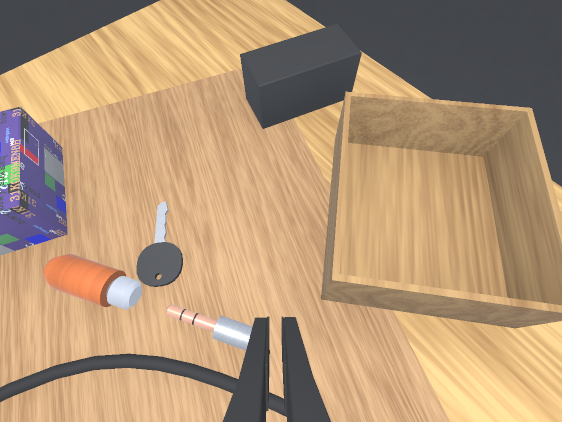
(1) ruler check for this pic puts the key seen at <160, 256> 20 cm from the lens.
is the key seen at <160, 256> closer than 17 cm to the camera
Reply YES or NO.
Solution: NO.
